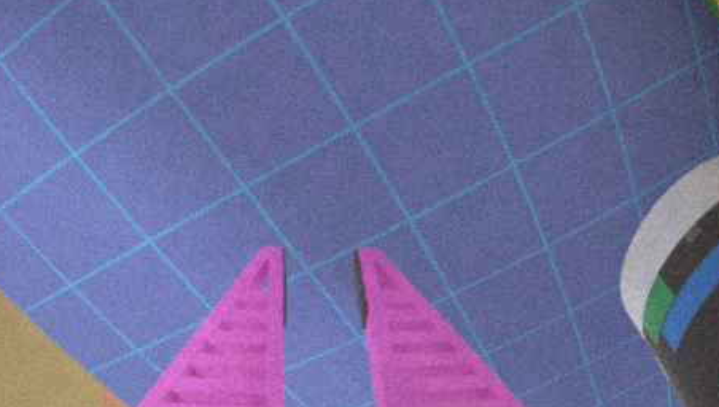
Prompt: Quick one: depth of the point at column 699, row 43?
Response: About 122 mm

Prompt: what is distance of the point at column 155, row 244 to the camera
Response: About 133 mm

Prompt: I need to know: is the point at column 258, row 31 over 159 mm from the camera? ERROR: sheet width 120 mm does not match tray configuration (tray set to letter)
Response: Nope

